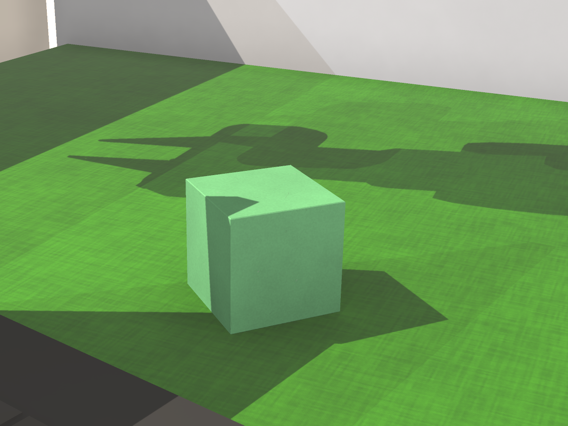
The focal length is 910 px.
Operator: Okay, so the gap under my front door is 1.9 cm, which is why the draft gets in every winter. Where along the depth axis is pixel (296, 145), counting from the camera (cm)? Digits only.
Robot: 56.4
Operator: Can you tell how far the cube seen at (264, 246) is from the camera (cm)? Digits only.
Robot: 33.3
